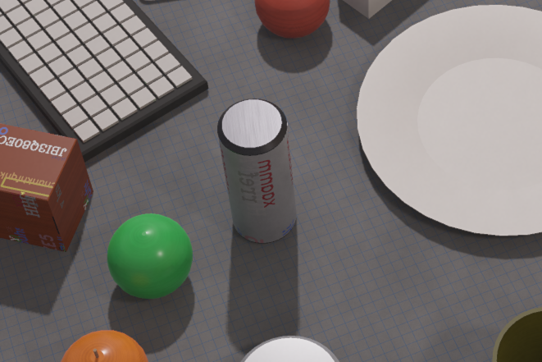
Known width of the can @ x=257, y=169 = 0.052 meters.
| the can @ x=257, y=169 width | 0.052 meters. |
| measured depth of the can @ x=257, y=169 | 1.022 meters. |
